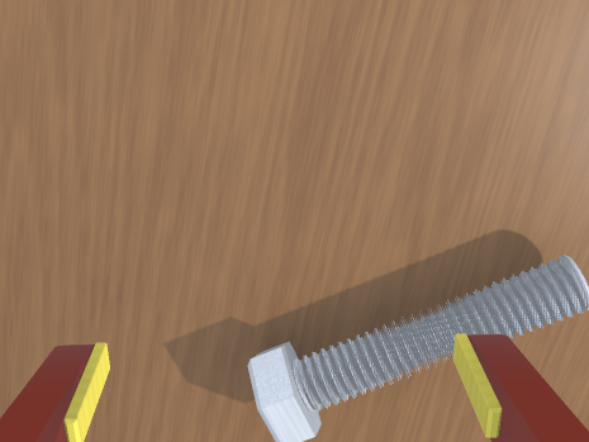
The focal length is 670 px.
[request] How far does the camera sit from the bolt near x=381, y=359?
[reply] 8.8 inches
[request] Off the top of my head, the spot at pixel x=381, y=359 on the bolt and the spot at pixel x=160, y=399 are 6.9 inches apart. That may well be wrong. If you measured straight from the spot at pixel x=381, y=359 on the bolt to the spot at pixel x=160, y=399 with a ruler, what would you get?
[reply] 3.4 inches
